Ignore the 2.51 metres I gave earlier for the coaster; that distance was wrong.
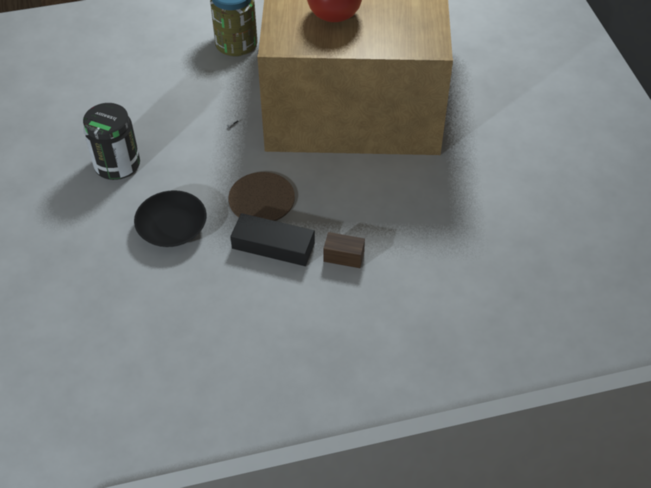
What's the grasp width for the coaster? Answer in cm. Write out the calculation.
Depth ≈ 148.0 cm
Edge pixels: (228, 192), (294, 198)
Size in pixels = √((294 − 228)² + (198 − 192)²) = 66 px
Focal length ≈ 960 px
Actual size = depth × size in pixels ÷ focal length = 148.0 × 66 ÷ 960 = 10.2 cm
